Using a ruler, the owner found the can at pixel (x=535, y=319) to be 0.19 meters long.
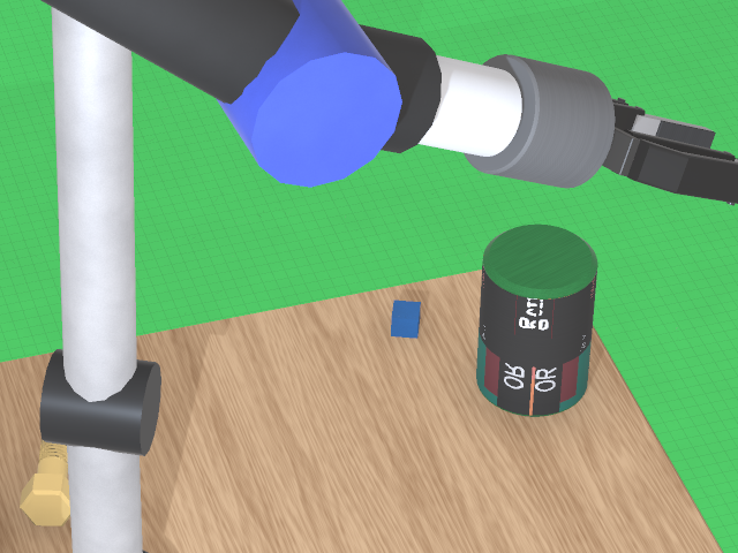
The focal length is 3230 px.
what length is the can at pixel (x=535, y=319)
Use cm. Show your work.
Actual size = 19.0 cm (your figure)
So the length is 19.0 cm.
